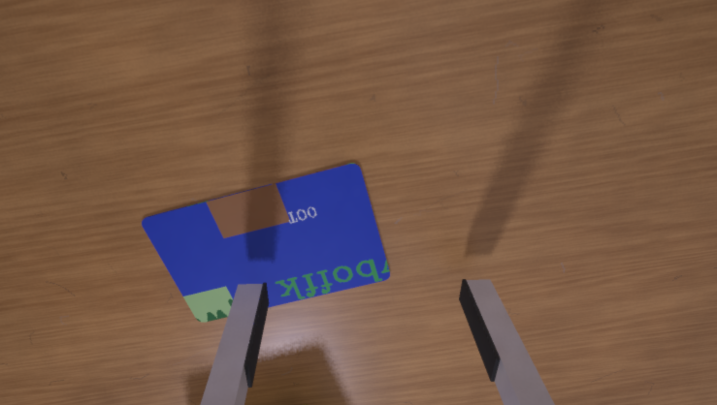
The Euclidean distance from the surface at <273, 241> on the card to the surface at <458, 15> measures 10.3cm.
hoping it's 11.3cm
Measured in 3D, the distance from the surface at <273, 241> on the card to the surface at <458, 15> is 10.3cm.
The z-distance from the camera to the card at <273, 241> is 15.7cm.
